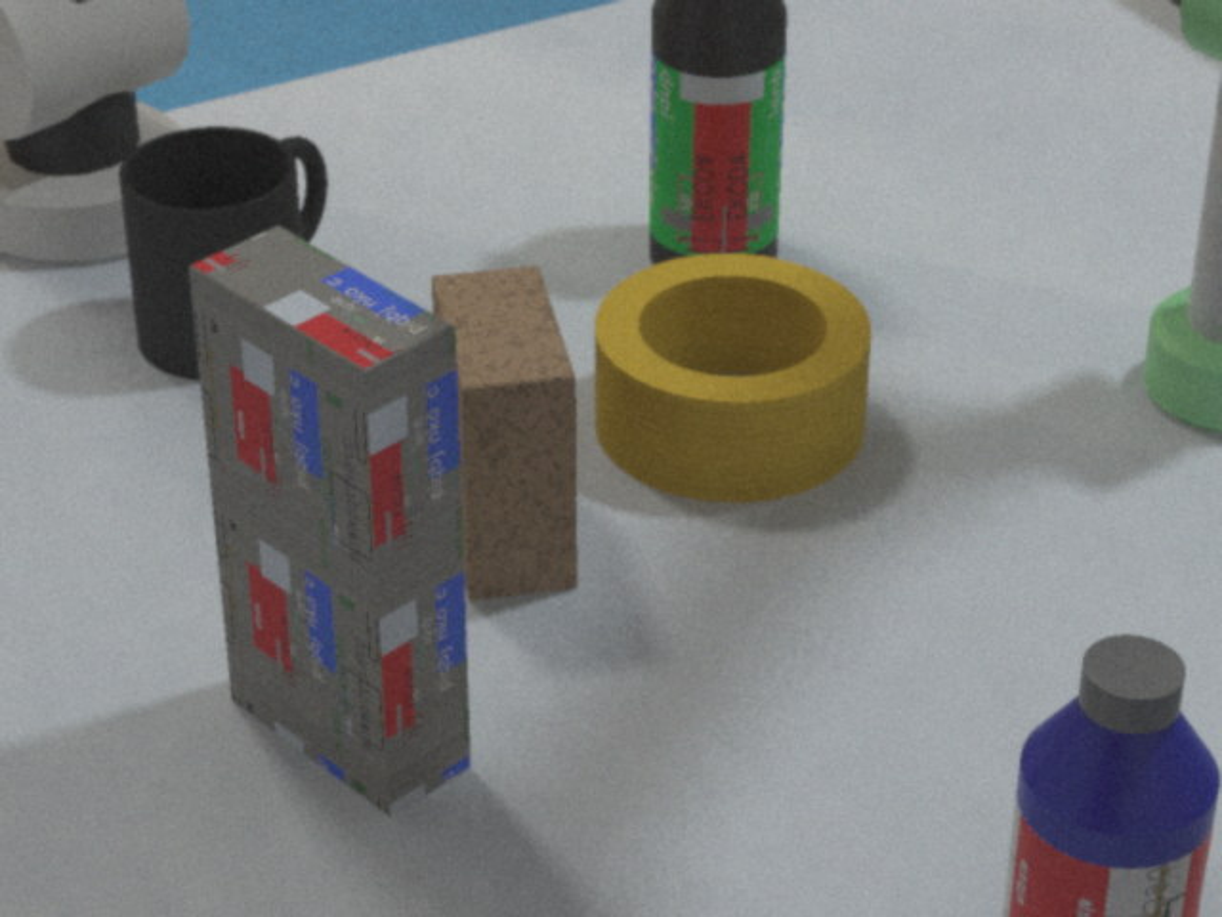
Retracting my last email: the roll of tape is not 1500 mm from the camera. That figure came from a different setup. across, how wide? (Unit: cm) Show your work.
Distance from the camera ≈ 111.3 cm
Edges: (594, 378), (867, 378)
Apparent span = 867 - 594 = 273 px
Focal length ≈ 2800 px
True span = distance from the camera * apparent span / focal length = 111.3 * 273 / 2800 = 10.9 cm
